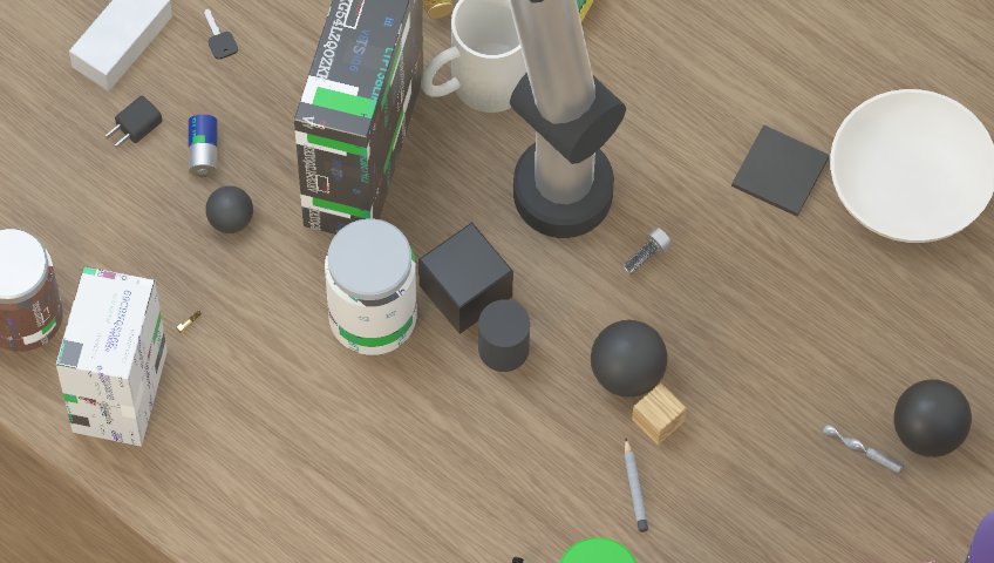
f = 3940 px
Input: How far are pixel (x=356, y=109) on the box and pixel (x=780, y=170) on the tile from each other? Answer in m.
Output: 0.43m
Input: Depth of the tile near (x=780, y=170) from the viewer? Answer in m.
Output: 3.5m
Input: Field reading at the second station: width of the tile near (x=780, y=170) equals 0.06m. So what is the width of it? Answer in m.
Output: 0.06m
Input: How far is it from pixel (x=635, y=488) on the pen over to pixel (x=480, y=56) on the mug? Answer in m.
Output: 0.38m
